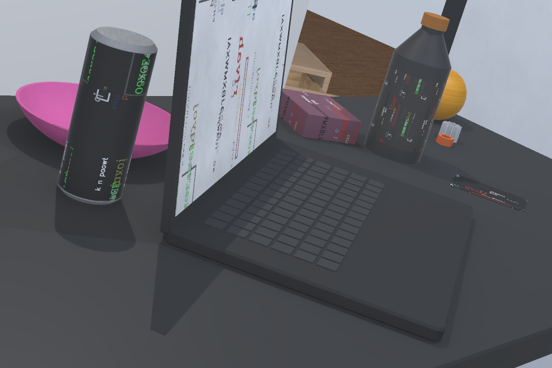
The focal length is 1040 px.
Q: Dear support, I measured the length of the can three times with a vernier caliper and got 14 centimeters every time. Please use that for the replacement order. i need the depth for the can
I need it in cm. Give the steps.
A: Actual size = 14.0 cm (as stated)
Edge pixels: (87, 203), (126, 30)
Size in the image = sqrt((126 - 87)^2 + (203 - 30)^2) = 177 px
Depth = focal length * actual size / size in the image = 1040 * 14.0 / 177 = 82.3 cm
